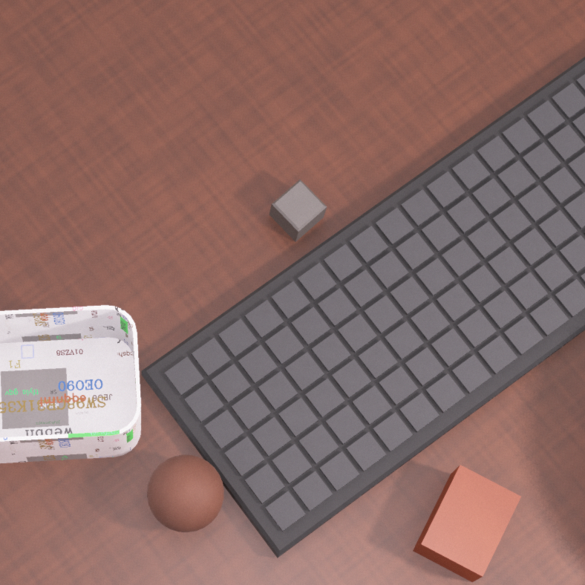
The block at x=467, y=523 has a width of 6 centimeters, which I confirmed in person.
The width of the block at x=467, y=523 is 6 centimeters.
